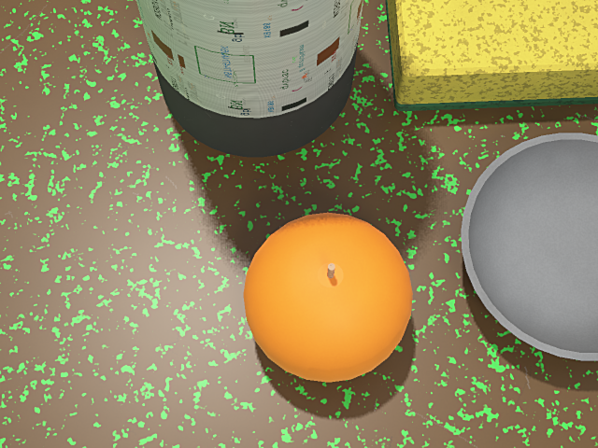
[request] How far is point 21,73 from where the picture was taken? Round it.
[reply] Approximately 45cm.
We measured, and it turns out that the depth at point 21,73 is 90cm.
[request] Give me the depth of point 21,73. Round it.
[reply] 90cm.
